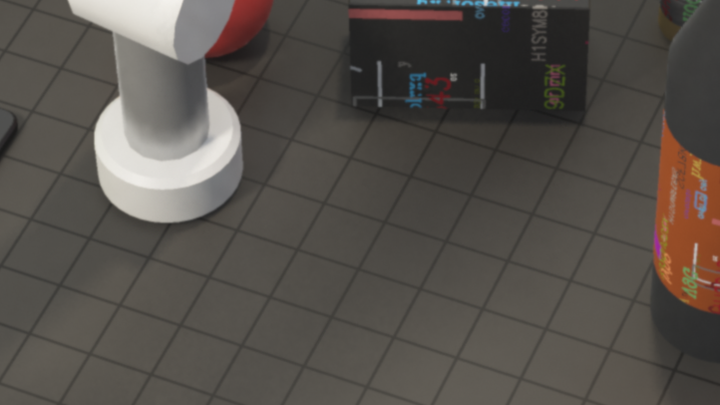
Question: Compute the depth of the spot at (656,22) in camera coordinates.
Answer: 1.88 m

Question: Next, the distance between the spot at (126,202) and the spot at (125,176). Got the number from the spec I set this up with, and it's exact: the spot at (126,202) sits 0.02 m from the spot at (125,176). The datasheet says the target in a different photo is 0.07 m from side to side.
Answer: 0.02 m

